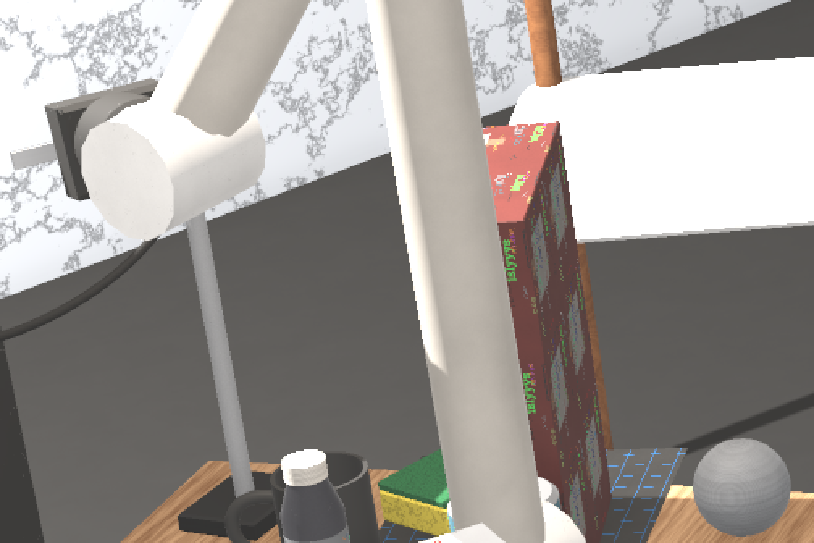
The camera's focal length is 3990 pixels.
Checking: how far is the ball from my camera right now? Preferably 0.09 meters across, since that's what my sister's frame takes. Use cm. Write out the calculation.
Physical size ≈ 6.6 cm
Edges: (693, 487), (790, 487)
Apparent size = 790 - 693 = 97 px
Depth = focal length * physical size / apparent size = 3990 * 6.6 / 97 = 271.5 cm
